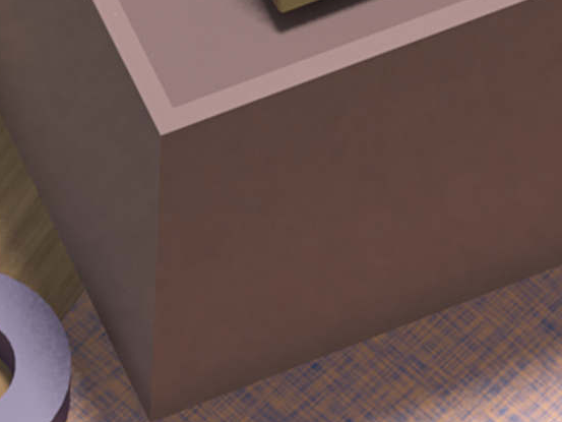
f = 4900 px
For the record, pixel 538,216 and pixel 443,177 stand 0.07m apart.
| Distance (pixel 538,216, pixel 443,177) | 0.07m |
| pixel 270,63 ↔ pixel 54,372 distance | 0.16m |
